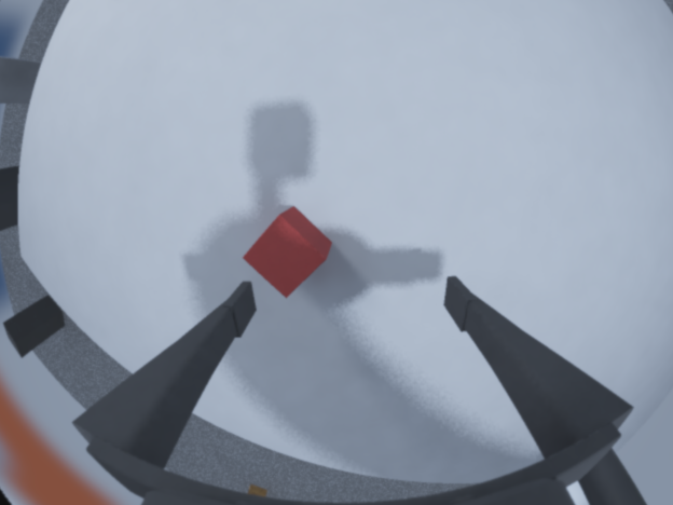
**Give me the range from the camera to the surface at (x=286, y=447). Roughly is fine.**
The z-distance from the camera to the surface at (x=286, y=447) is 28 centimetres.

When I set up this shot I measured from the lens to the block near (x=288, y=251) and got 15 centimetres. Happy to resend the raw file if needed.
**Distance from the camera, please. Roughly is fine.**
The camera sees the block near (x=288, y=251) at a depth of 15 centimetres.

